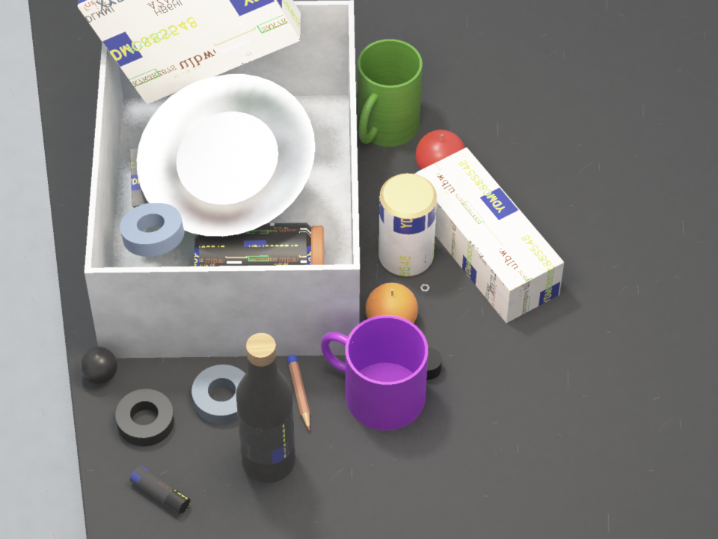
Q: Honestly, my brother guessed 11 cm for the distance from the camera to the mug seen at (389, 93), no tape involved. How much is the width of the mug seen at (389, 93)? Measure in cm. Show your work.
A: Distance ≈ 244.0 cm
Opposite edges: (357, 92), (420, 92)
Size in pixels = 420 - 357 = 63 px
Focal length ≈ 1990 px
True size = distance · size in pixels / focal length = 244.0 · 63 / 1990 = 7.7 cm
